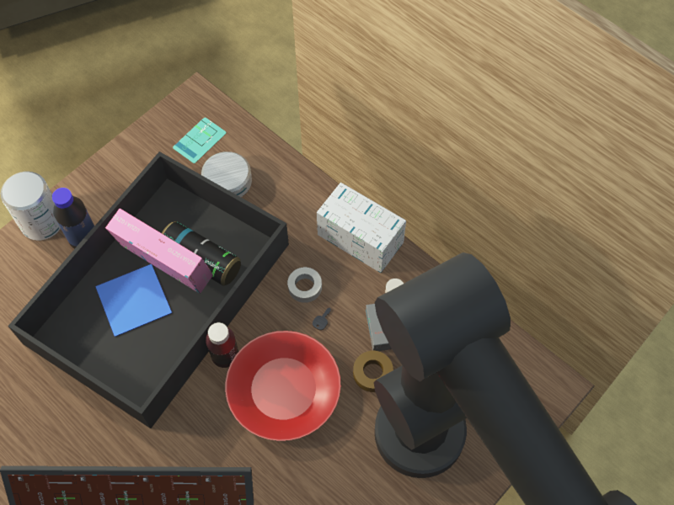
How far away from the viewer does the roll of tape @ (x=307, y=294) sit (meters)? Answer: 1.5 m.
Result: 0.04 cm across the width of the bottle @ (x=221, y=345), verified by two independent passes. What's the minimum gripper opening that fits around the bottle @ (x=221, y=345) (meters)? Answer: 0.04 cm can't be right. It looks like about 0.04 m.
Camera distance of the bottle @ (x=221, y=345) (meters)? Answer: 1.4 m.
